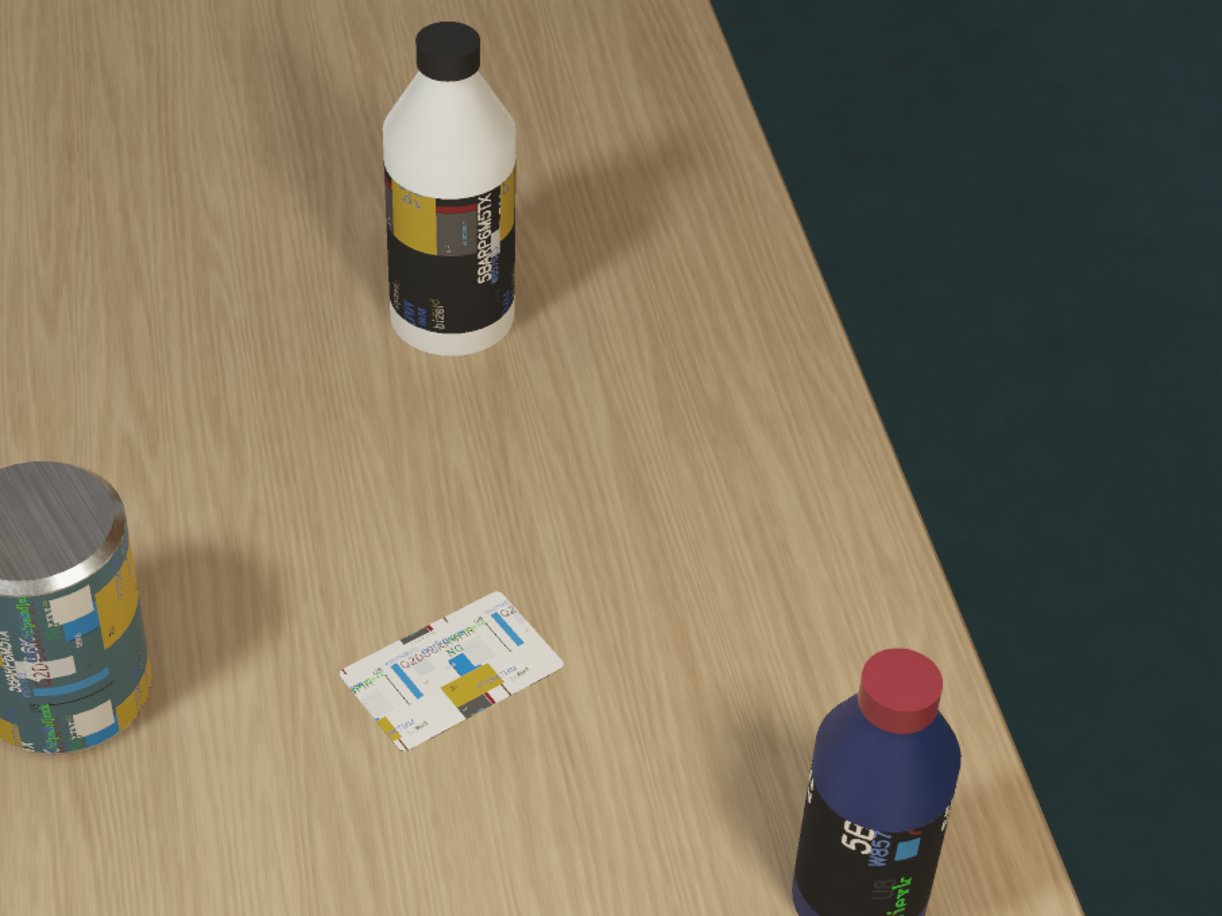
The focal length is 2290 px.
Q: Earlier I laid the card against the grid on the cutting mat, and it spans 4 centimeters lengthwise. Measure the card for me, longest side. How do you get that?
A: Real size: about 4.0 cm (from the question)
There's nothing to calculate: the length is 4.0 cm.
